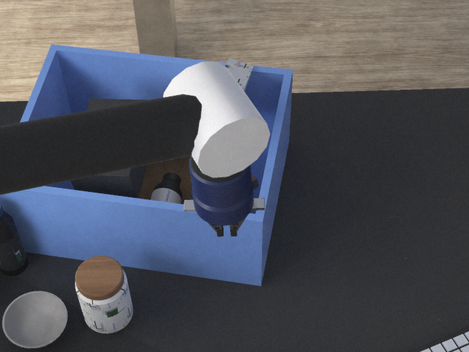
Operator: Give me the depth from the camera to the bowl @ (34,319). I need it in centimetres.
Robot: 141 centimetres
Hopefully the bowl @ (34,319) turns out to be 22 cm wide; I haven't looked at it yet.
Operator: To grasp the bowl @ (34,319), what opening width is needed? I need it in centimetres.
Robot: 10 centimetres
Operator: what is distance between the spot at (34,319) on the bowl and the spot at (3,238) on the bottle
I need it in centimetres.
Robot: 13 centimetres
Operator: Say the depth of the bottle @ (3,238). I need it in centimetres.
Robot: 138 centimetres
